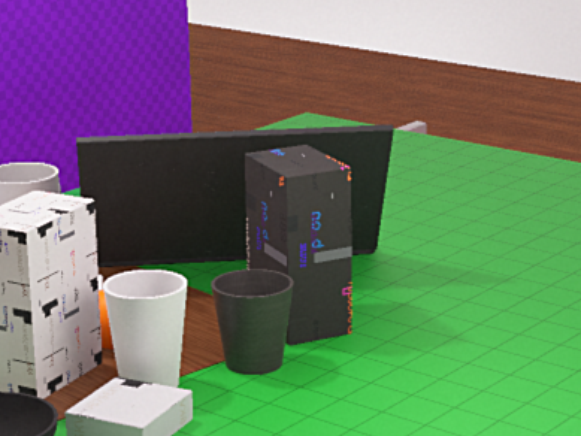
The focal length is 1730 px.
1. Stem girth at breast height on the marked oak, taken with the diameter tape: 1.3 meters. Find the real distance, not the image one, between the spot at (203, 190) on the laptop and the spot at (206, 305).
0.12 meters
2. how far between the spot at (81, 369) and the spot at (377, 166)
0.4 meters
